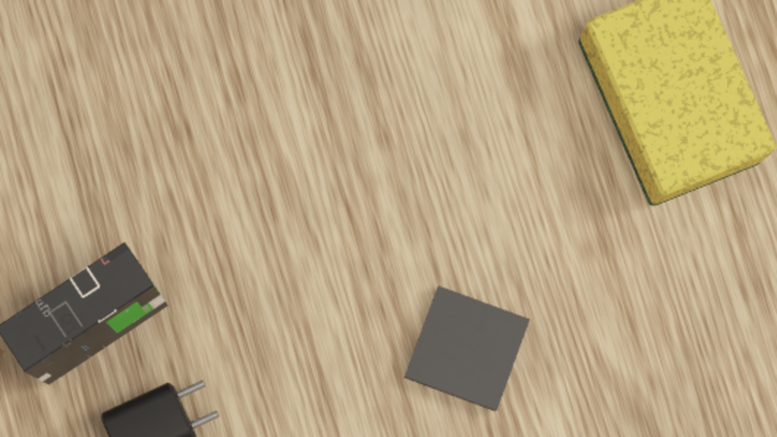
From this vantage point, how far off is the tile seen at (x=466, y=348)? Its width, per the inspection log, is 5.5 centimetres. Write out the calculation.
True size = 5.5 cm (given)
Edges: (420, 331), (511, 365)
Size in pixels = sqrt((511 - 420)^2 + (365 - 331)^2) = 97 px
Focal length ≈ 1570 px
Distance from the camera = focal length * true size / size in pixels = 1570 * 5.5 / 97 = 89.0 cm
